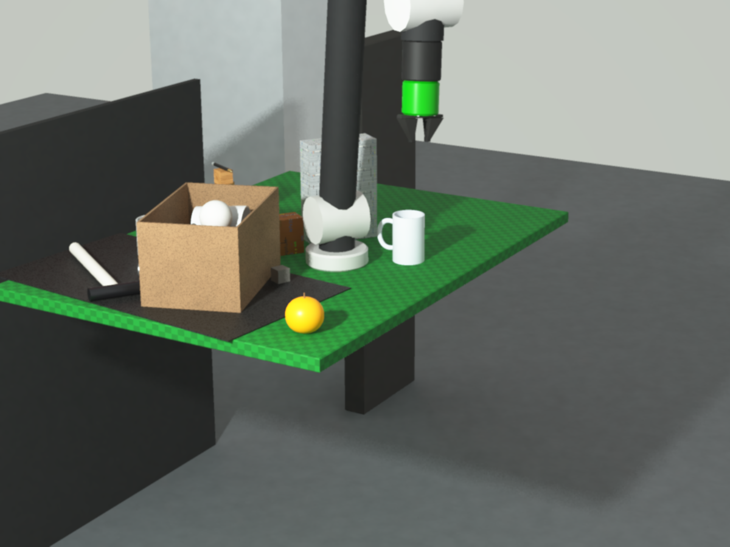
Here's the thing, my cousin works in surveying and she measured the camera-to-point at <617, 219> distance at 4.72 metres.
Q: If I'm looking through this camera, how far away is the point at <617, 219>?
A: 4.72 metres
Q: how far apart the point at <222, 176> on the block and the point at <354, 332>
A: 0.49 metres
